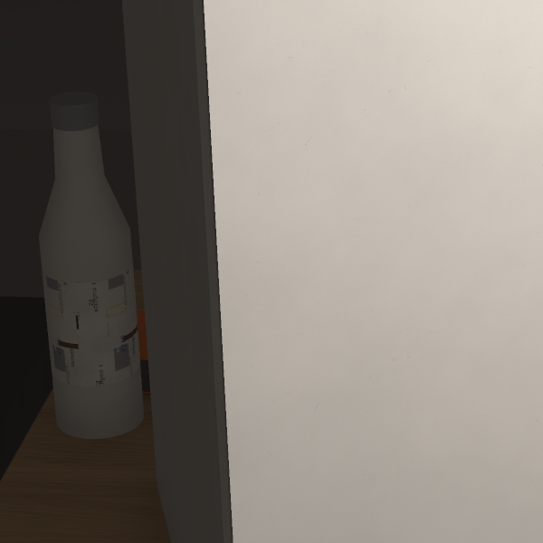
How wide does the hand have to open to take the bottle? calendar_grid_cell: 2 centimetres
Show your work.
Depth ≈ 120.7 cm
Endpoints: (41, 269), (132, 260)
Span in pixels = √((132 - 41)² + (269 - 260)²) = 91 px
Focal length ≈ 1830 px
True span = depth · span in pixels / focal length = 120.7 · 91 / 1830 = 6.0 cm
